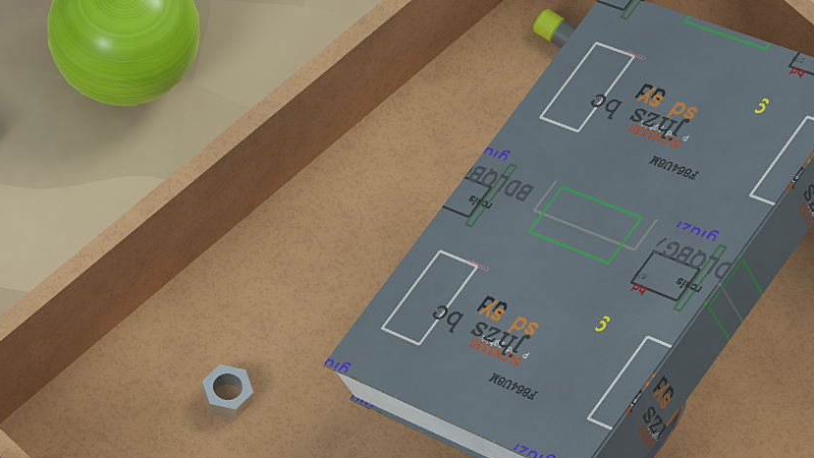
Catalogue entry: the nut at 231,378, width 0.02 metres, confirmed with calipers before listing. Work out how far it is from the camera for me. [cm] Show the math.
True span = 2.0 cm (given)
Endpoints: (202, 386), (252, 397)
Apparent span = √((252 − 202)² + (397 − 386)²) = 51 px
Focal length ≈ 3610 px
Distance = focal length × true span / apparent span = 3610 × 2.0 / 51 = 141.6 cm
